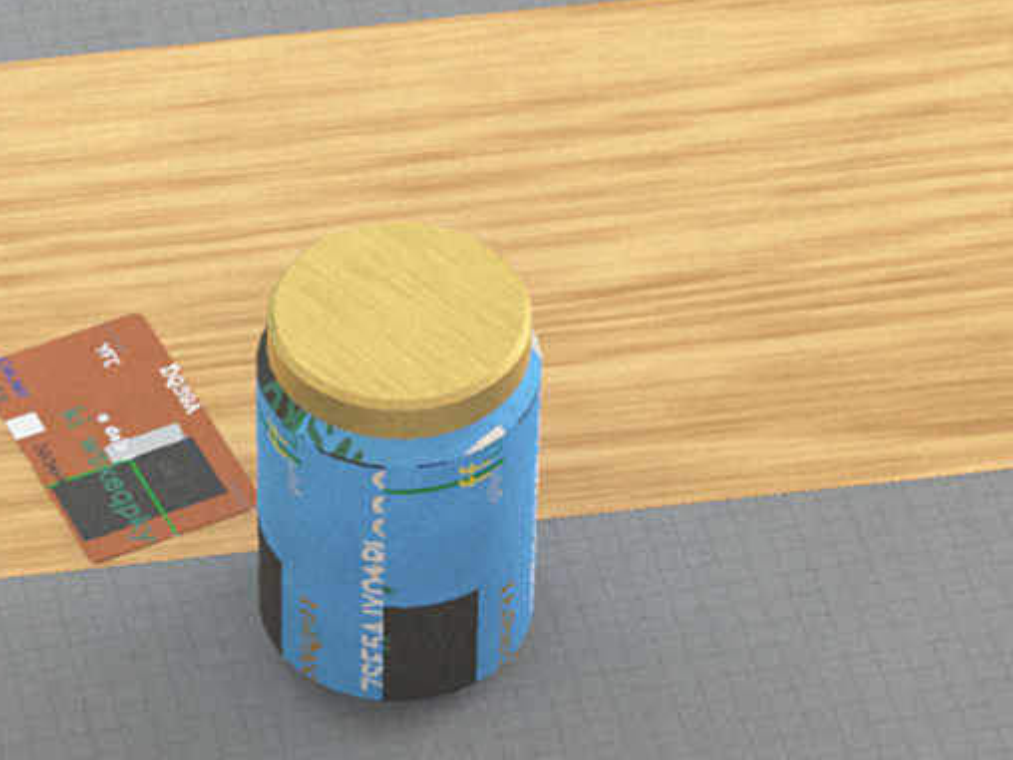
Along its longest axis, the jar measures 0.13 m.
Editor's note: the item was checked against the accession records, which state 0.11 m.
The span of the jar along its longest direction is 0.11 m.
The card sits 1.45 m from the camera.
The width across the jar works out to 0.06 m.
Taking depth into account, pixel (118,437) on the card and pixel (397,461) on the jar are 0.14 m apart.
